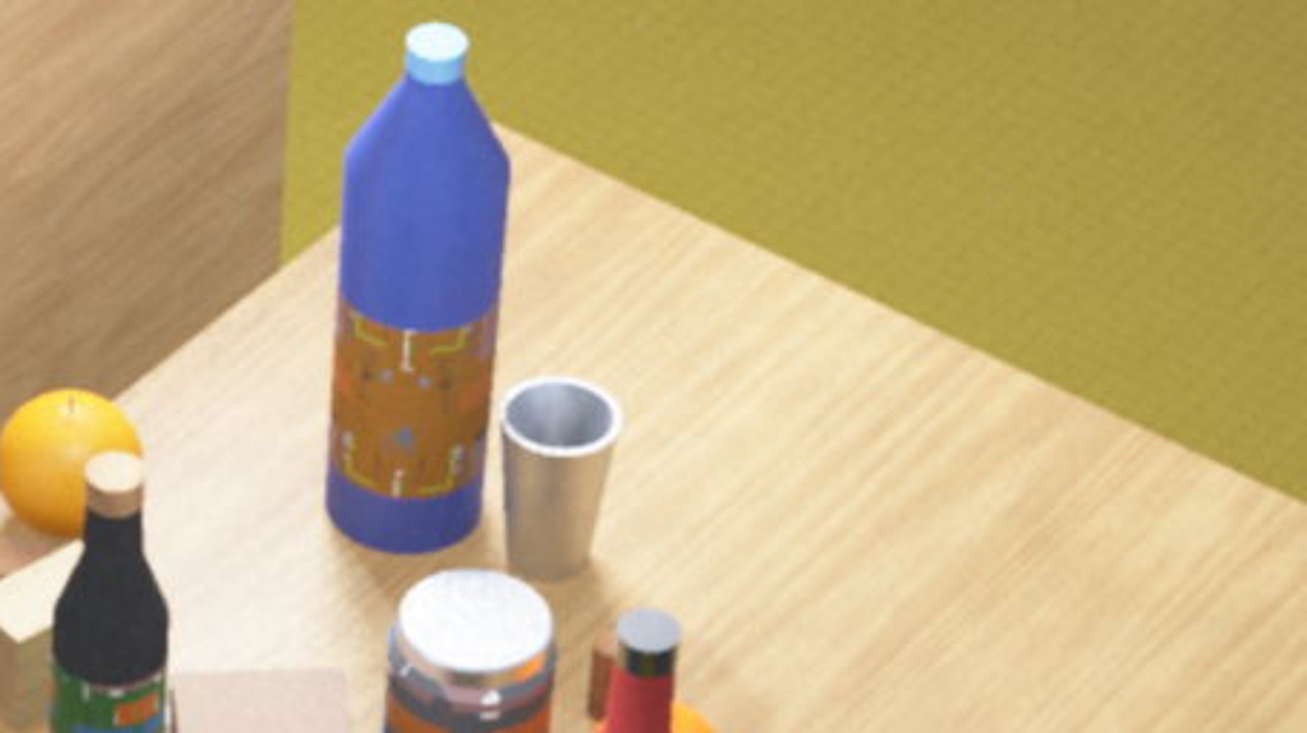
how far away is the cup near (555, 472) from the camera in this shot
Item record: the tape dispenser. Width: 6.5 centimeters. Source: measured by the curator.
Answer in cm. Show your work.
Actual size ≈ 5.5 cm
Edges: (504, 480), (607, 480)
Size in the image = 607 − 504 = 103 px
Focal length ≈ 5890 px
Distance = focal length × actual size / size in the image = 5890 × 5.5 / 103 = 314.5 cm
